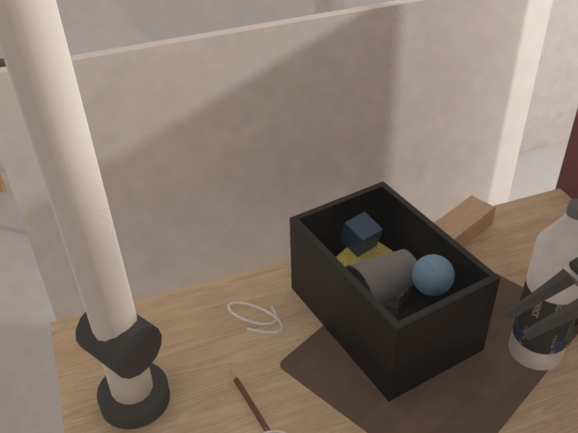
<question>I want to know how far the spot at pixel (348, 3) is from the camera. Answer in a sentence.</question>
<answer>The spot at pixel (348, 3) has a depth from the camera of 461.1 cm.</answer>
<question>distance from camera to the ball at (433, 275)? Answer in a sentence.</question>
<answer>Measured from the camera, the ball at (433, 275) is 107.9 cm away.</answer>
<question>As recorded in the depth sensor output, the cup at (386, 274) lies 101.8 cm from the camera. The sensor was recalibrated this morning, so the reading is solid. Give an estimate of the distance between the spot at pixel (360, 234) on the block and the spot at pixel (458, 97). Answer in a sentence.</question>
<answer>The 3D distance between the spot at pixel (360, 234) on the block and the spot at pixel (458, 97) comes to 44.5 cm.</answer>
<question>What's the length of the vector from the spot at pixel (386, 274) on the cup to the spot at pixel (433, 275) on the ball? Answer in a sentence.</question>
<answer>Going straight from the spot at pixel (386, 274) on the cup to the spot at pixel (433, 275) on the ball covers 6.9 cm.</answer>
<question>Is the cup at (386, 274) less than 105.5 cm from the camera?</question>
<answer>Yes.</answer>
